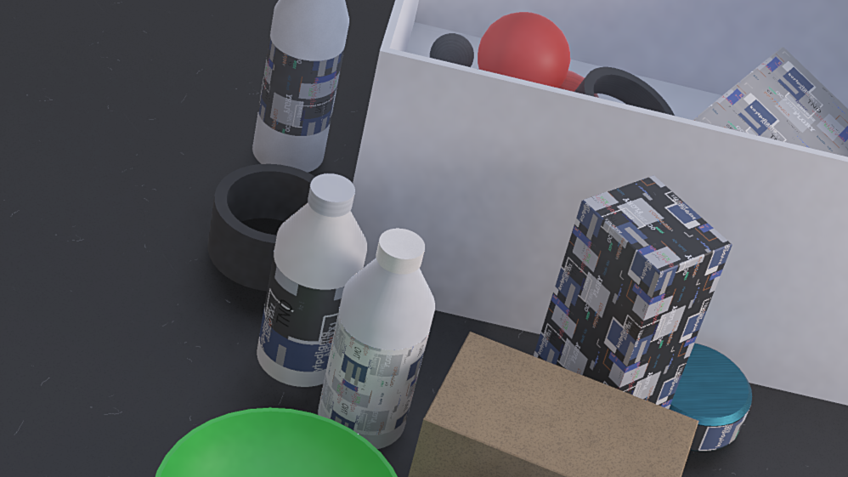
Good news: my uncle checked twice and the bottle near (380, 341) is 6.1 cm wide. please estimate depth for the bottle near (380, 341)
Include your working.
Physical size = 6.1 cm (as stated)
Endpoints: (335, 325), (424, 347)
Size in the image = sqrt((424 - 335)^2 + (347 - 325)^2) = 92 px
Focal length ≈ 1610 px
Distance = focal length * physical size / size in the image = 1610 * 6.1 / 92 = 106.8 cm
